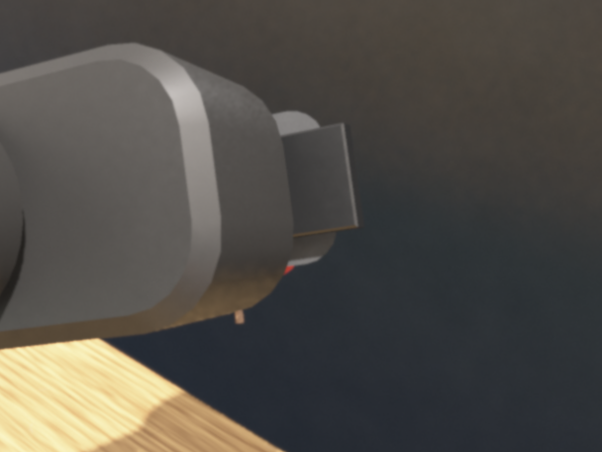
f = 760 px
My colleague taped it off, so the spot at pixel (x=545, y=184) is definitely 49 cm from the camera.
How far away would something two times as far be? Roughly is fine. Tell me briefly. Going by the figure you gave, it's 98 cm.
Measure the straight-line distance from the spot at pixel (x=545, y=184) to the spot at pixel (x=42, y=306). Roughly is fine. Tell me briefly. It comes to 41 cm.
